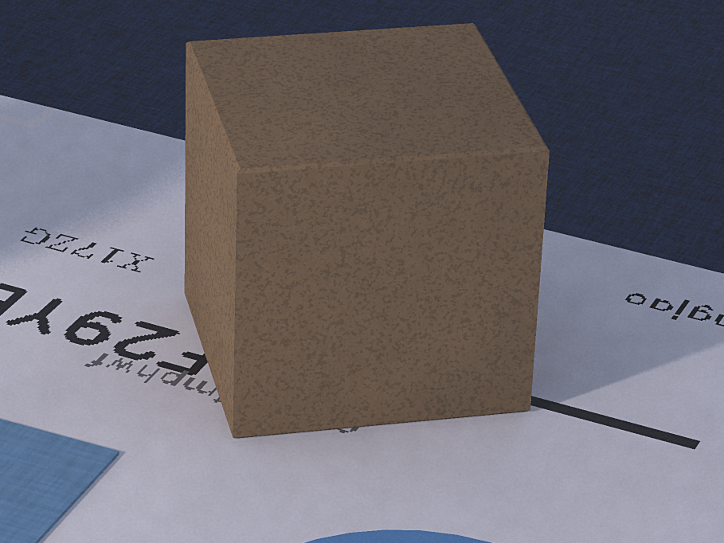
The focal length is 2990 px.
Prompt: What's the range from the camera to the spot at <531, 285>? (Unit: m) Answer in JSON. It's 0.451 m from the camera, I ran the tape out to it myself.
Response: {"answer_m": 0.451}

